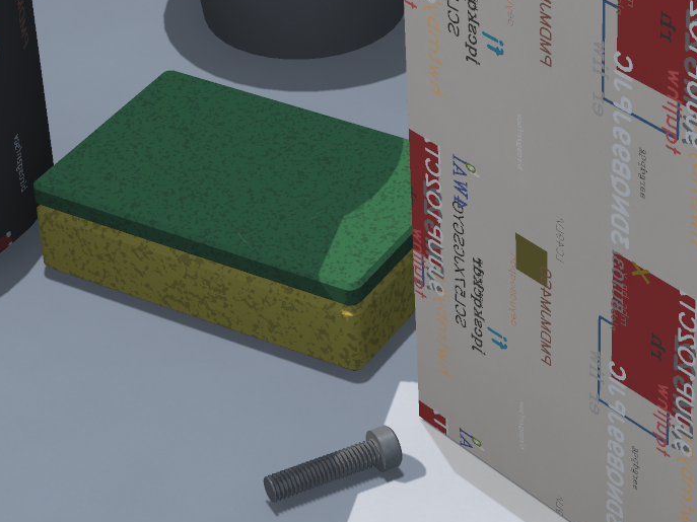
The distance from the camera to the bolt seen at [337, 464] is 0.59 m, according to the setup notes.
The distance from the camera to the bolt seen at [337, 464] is 0.59 m.
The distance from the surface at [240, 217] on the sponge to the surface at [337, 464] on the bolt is 0.07 m.
